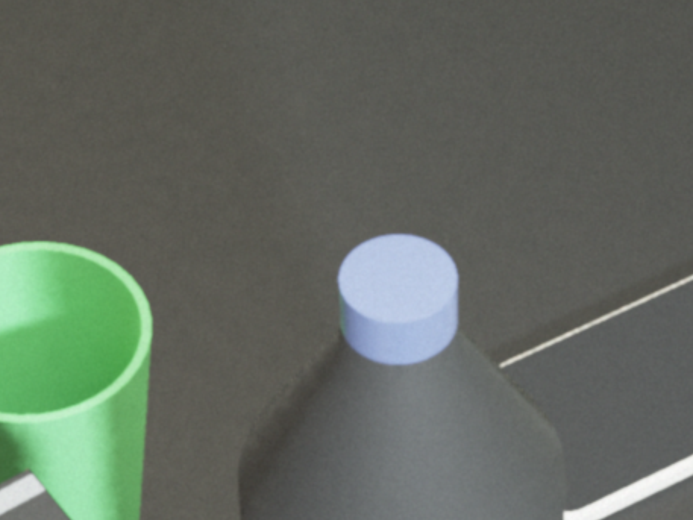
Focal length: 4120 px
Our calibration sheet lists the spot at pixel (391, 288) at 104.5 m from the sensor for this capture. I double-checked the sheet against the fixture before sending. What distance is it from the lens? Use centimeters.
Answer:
104.5 m can't be right. It looks like about 104.5 centimetres.
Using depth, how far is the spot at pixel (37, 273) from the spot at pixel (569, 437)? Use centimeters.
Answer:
about 19.7 centimetres
